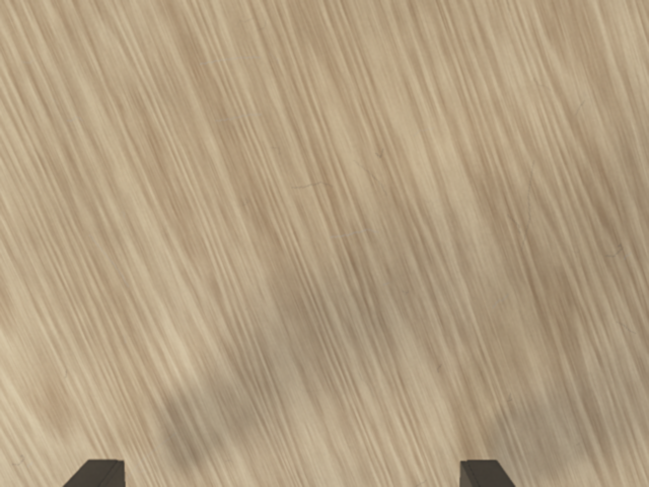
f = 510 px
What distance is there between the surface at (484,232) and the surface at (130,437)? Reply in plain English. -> The 3D distance between the surface at (484,232) and the surface at (130,437) comes to 5.1 inches.
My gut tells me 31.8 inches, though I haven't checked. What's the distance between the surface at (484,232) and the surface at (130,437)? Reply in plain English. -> Measured point to point, the surface at (484,232) and the surface at (130,437) are 5.1 inches apart.
